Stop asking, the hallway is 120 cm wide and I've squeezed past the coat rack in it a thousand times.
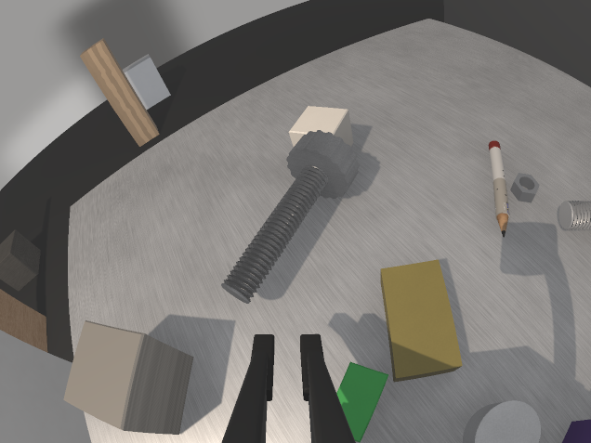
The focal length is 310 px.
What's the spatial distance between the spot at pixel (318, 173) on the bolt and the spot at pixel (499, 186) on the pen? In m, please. 0.13m
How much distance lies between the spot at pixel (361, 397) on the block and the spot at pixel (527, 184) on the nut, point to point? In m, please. 0.19m
